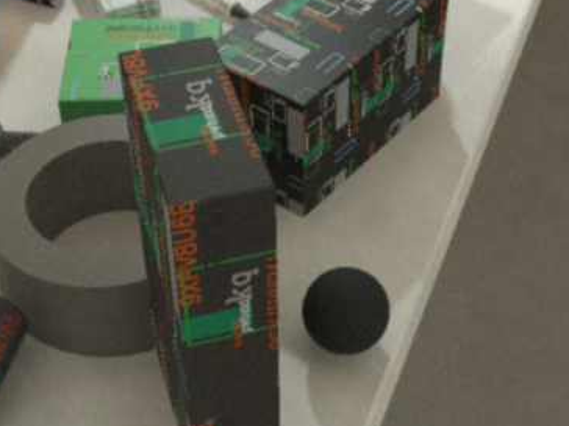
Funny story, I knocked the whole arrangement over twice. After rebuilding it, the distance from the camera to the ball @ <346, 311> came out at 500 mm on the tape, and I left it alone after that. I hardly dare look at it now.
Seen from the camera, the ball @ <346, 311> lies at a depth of 500 mm.
